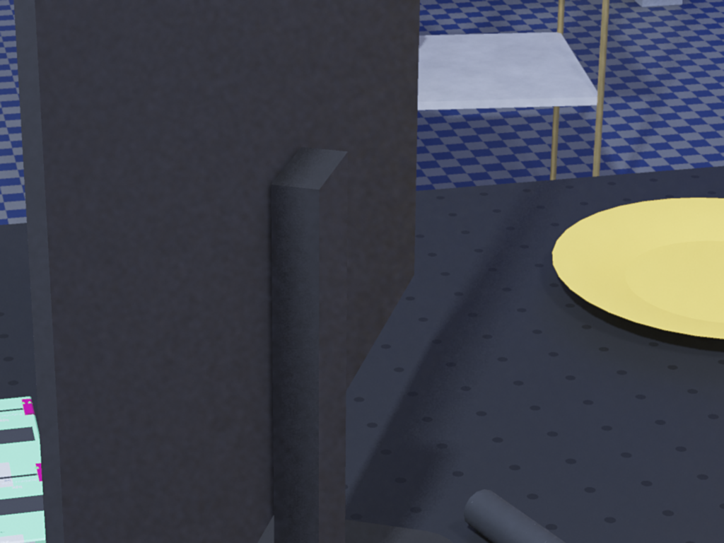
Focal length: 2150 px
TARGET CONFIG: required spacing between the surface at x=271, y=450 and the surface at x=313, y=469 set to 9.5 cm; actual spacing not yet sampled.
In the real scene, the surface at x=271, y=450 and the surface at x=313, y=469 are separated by 2.5 cm, point to point.
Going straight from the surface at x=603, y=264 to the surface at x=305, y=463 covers 57.8 cm.
